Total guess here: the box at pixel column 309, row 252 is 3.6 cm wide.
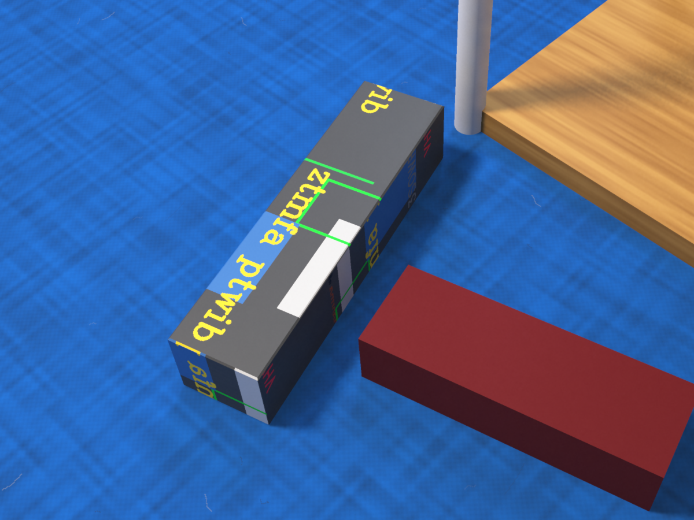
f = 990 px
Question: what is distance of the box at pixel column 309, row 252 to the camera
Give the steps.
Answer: Actual span ≈ 5.7 cm
Endpoints: (263, 213), (364, 278)
Span in pixels = √((364 - 263)² + (278 - 213)²) = 120 px
Distance = focal length × actual span / span in pixels = 990 × 5.7 / 120 = 47.0 cm
